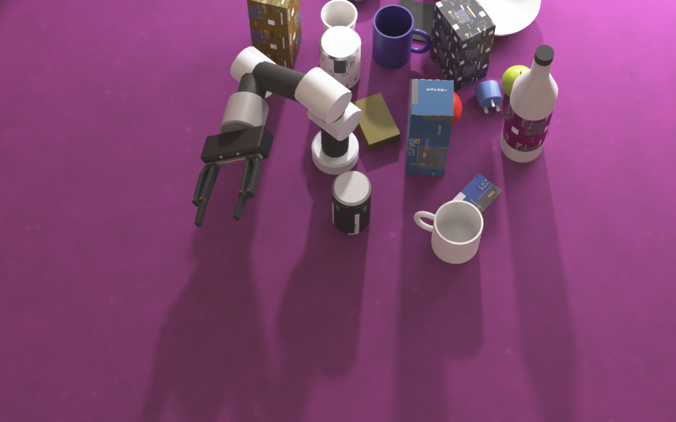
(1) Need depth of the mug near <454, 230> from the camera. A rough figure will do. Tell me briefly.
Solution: Its depth is about 7 feet.
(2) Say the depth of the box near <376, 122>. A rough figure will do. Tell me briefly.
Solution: About 8 feet from the camera.
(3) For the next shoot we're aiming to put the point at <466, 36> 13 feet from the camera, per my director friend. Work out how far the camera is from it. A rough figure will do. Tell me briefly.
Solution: Depth: 7 feet.
